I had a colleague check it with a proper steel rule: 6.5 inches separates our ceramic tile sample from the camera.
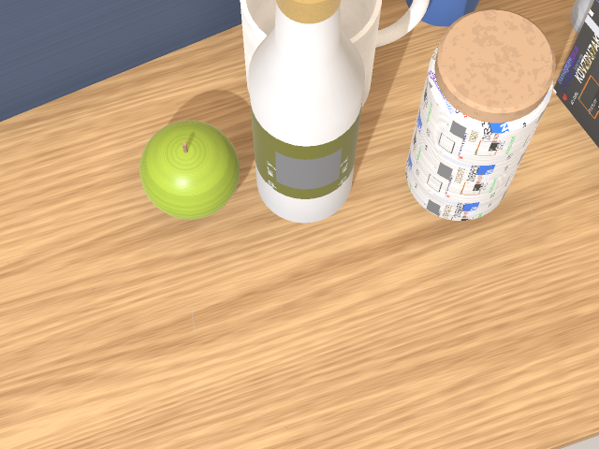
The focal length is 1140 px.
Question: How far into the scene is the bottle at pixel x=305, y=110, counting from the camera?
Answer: 22.2 inches

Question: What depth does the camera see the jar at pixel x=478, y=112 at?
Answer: 22.3 inches

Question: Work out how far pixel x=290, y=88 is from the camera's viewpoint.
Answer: 21.9 inches

